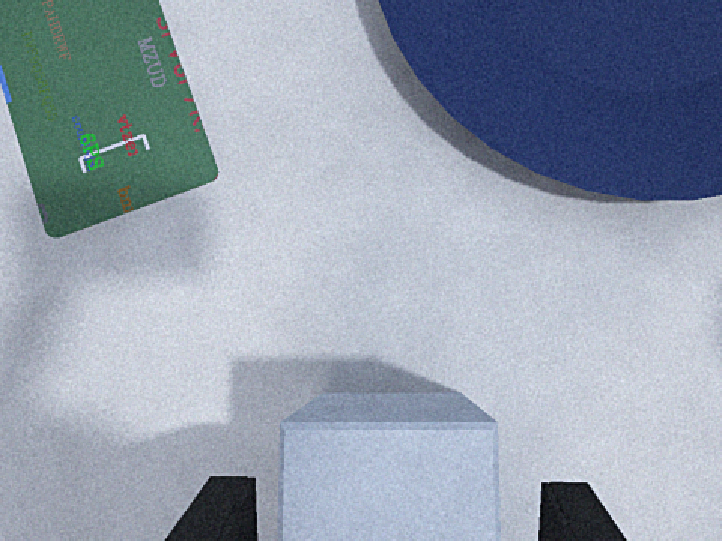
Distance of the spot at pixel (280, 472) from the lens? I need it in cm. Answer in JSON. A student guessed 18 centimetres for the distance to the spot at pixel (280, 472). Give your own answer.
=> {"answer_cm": 9.9}
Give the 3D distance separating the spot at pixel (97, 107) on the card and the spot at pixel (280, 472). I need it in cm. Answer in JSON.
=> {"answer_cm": 13.1}
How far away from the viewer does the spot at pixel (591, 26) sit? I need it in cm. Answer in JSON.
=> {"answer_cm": 16.3}
